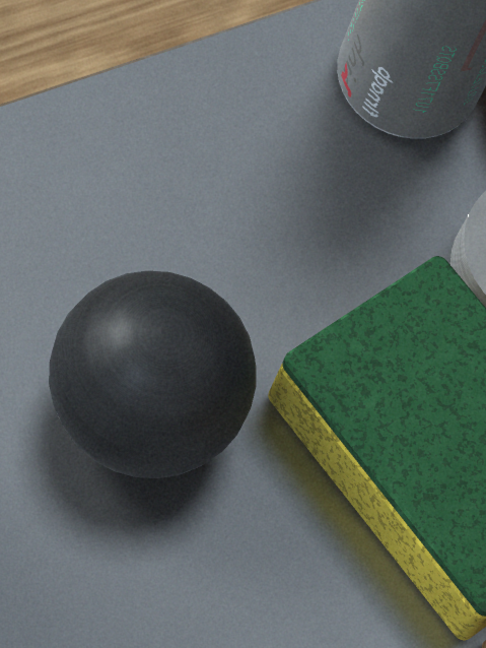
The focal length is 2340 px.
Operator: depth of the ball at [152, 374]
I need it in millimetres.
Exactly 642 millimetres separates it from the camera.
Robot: 642
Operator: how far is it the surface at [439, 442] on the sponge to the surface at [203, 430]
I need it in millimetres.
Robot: 73
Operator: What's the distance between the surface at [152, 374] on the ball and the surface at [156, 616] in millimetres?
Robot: 77
